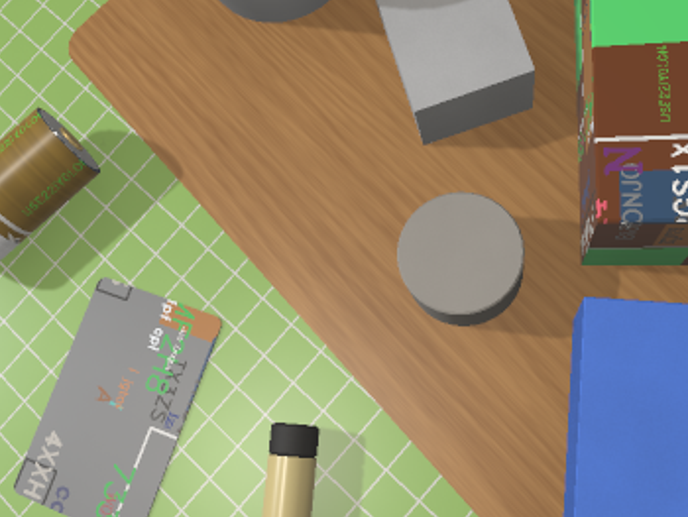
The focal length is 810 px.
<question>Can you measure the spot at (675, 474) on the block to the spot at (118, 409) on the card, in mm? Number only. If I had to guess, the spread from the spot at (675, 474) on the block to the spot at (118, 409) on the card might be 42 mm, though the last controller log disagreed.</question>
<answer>191</answer>
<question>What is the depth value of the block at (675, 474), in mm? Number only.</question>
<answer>217</answer>
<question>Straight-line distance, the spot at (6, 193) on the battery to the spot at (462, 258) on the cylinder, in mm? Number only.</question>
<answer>167</answer>
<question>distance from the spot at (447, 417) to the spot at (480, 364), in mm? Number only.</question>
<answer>21</answer>
